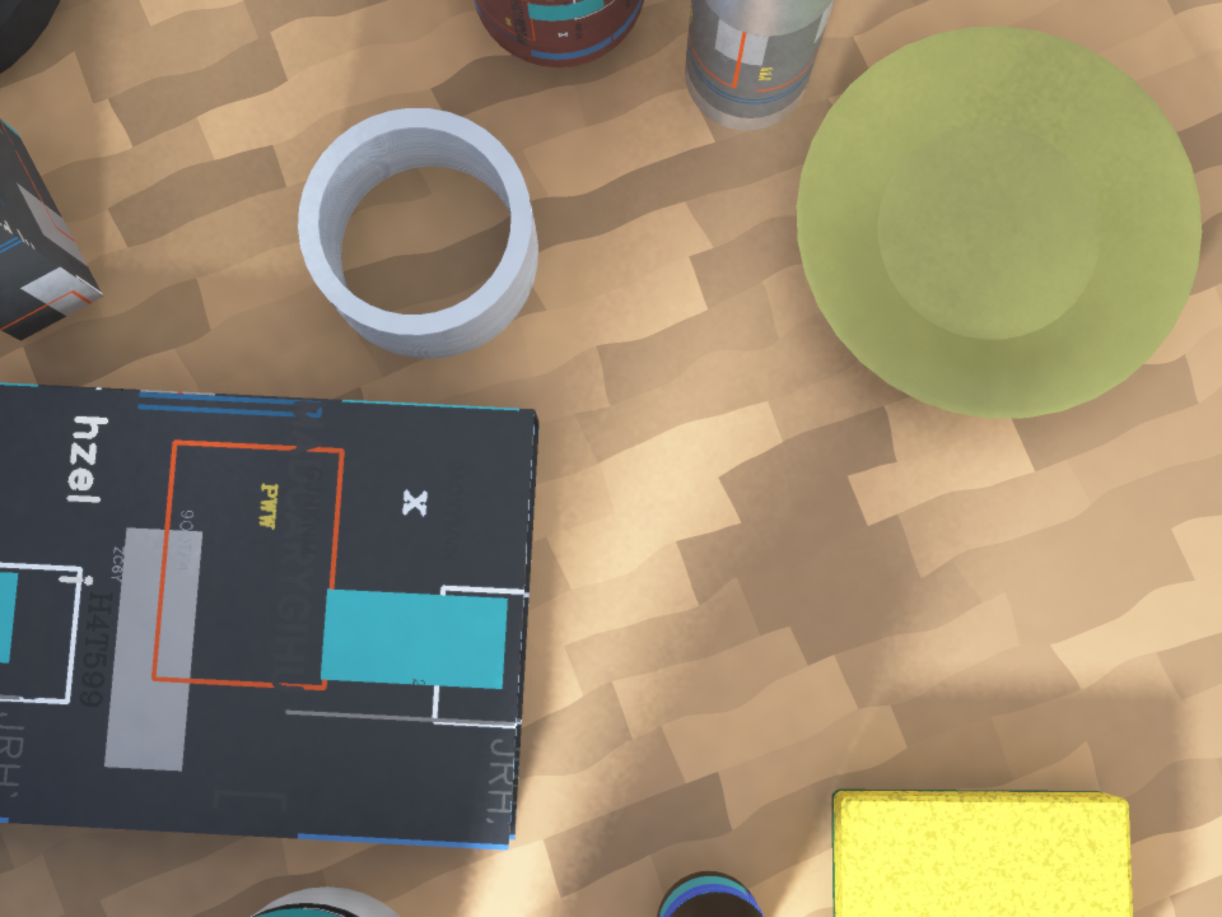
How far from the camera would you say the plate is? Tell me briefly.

0.634 metres or so.

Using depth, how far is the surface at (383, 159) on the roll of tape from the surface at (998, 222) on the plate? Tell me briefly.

Around 0.259 metres.

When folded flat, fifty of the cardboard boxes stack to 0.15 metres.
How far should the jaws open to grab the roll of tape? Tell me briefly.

Just about 0.091 metres.

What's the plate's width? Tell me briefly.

Just about 0.165 metres.

